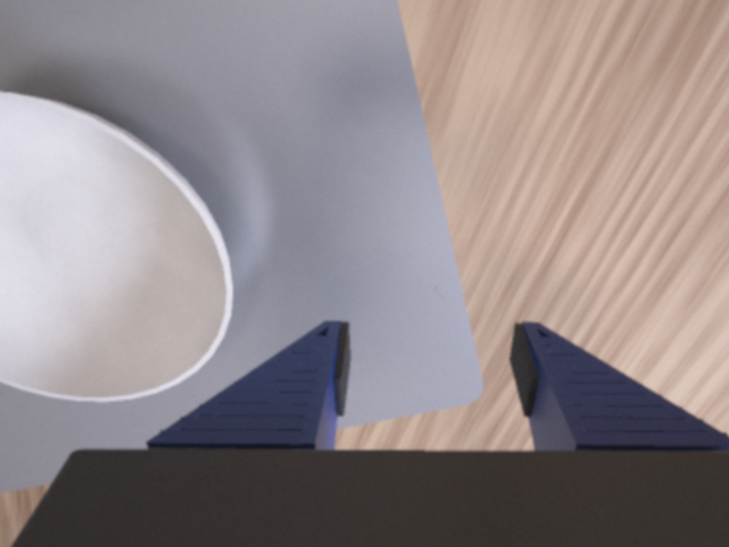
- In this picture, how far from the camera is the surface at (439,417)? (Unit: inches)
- Approximately 15.2 in
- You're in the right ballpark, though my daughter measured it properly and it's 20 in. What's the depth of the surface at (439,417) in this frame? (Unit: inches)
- 20 in
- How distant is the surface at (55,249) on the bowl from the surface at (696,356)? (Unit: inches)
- Approximately 21.5 in
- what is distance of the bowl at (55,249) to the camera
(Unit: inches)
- Approximately 16.3 in
